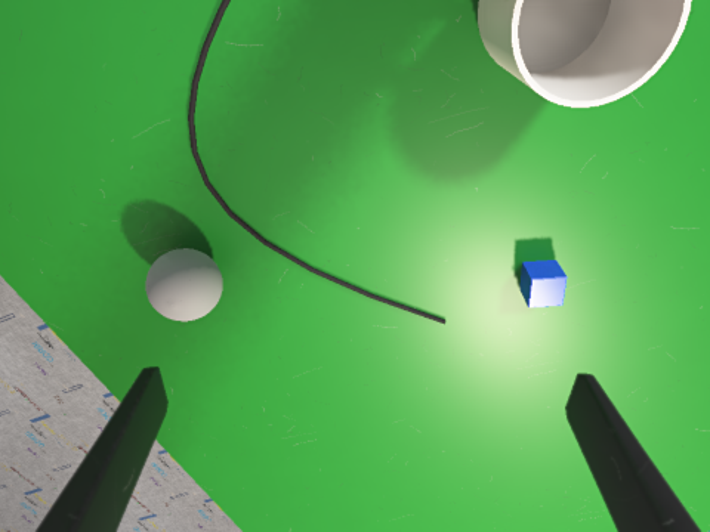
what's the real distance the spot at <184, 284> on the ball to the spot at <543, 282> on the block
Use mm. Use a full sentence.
The vector from the spot at <184, 284> on the ball to the spot at <543, 282> on the block has a length of 272mm.
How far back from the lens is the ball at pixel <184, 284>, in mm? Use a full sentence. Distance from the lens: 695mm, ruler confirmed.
The distance between the lens and the ball at pixel <184, 284> is 695mm.
